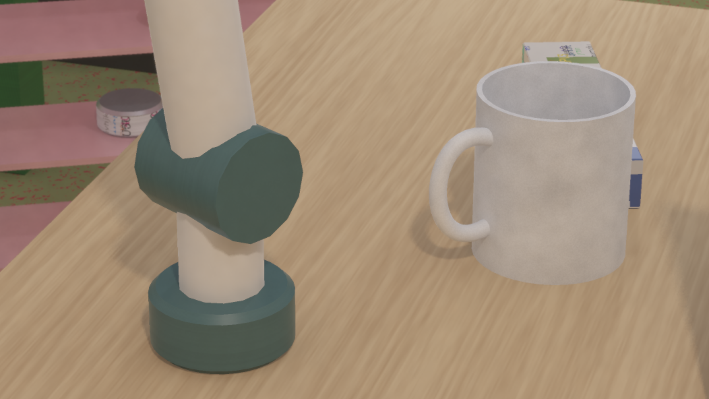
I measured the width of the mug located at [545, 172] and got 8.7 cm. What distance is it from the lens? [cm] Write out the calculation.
Physical size = 8.7 cm, as given
Edges: (434, 165), (629, 178)
Size in pixels = √((629 - 434)² + (178 - 165)²) = 195 px
Focal length ≈ 2070 px
Depth = focal length × physical size / size in pixels = 2070 × 8.7 / 195 = 92.4 cm
